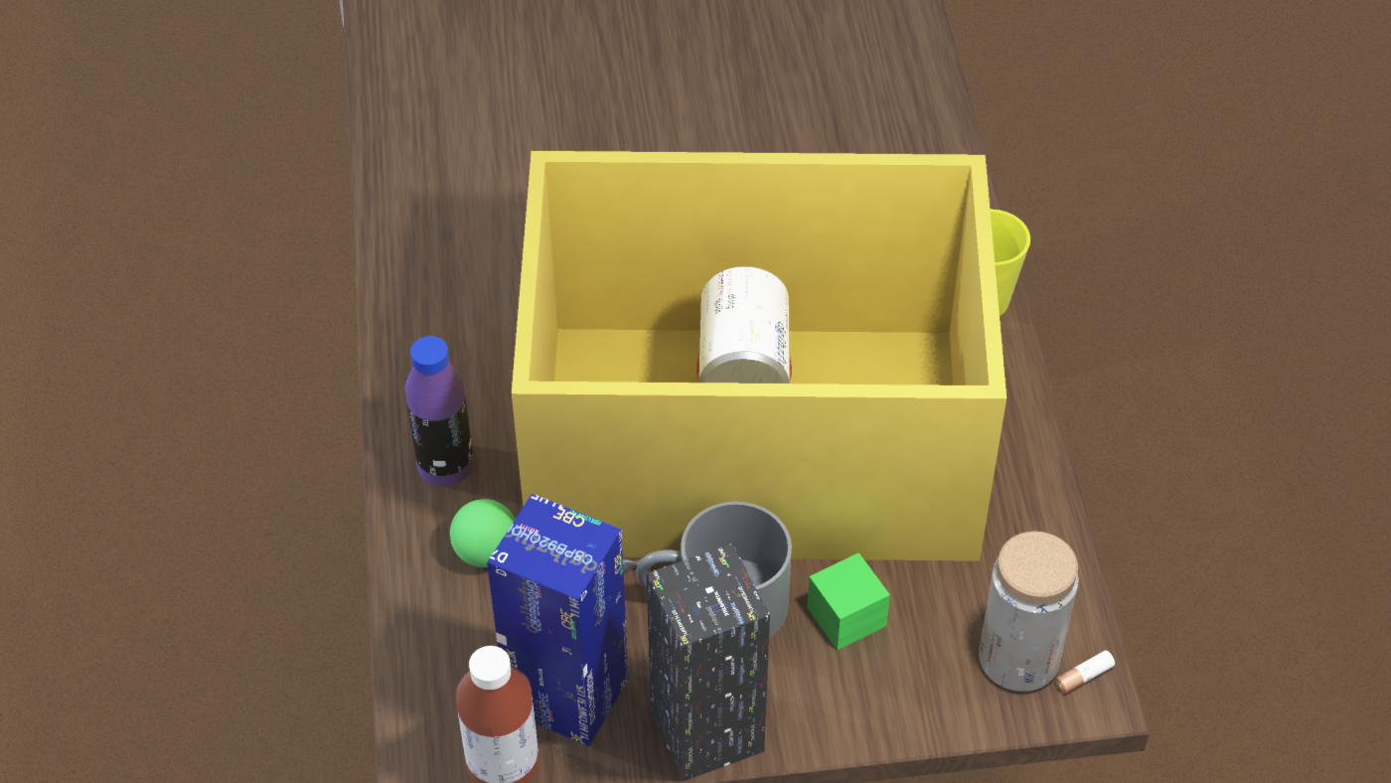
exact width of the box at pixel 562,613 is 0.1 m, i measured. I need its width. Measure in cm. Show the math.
True span ≈ 10.0 cm (as stated)
There's nothing to calculate: the width is 10.0 cm.
